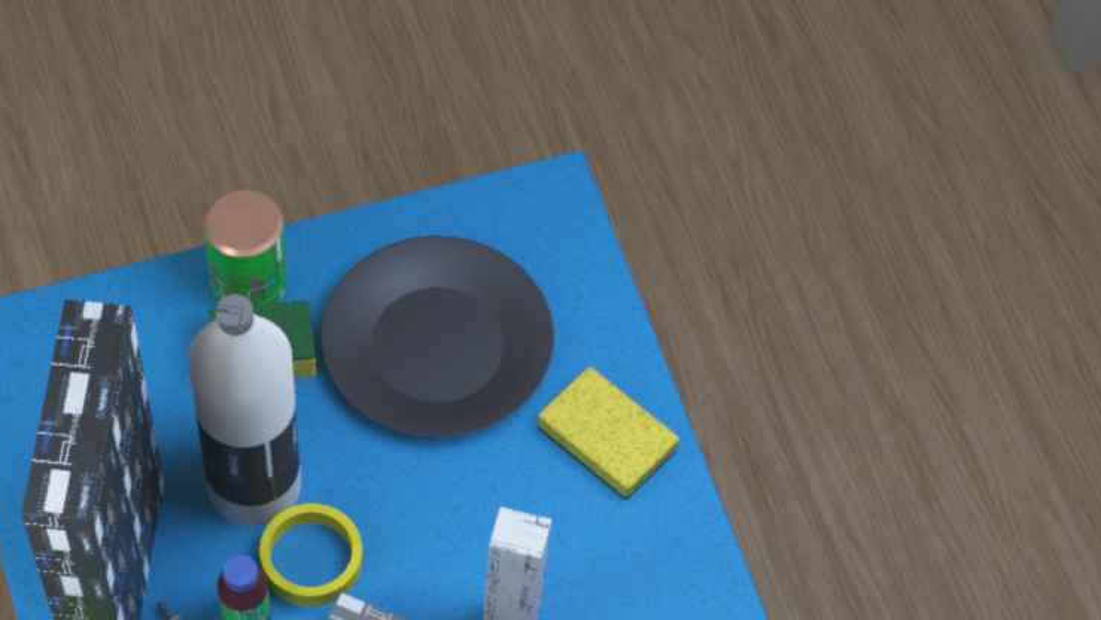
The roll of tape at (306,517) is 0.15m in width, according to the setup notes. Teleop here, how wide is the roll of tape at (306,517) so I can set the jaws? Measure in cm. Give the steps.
True size ≈ 15.0 cm (given)
There's nothing to calculate: the width is 15.0 cm.
